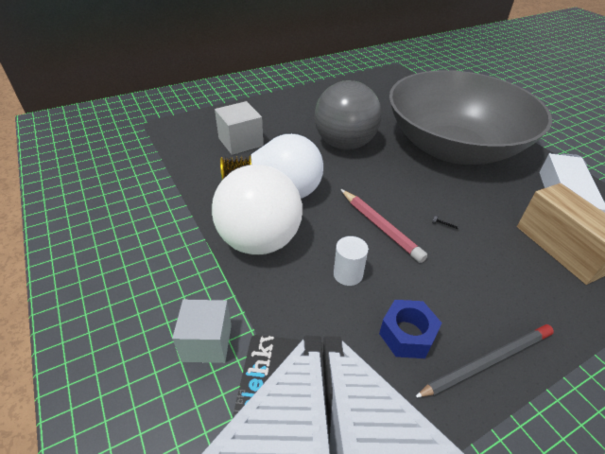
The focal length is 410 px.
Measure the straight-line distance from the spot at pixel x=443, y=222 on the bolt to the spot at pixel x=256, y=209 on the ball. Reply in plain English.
Estimated: 16.5 cm.
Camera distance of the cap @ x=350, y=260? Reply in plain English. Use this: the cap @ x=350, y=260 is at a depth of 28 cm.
28 cm.
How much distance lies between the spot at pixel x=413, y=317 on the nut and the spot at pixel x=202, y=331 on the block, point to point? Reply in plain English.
I get 13.6 cm.
